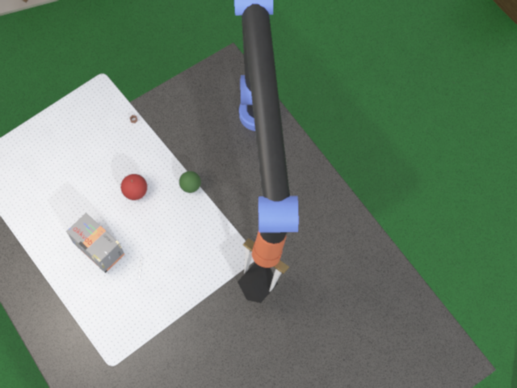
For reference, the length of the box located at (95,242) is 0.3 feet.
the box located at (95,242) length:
0.3 feet
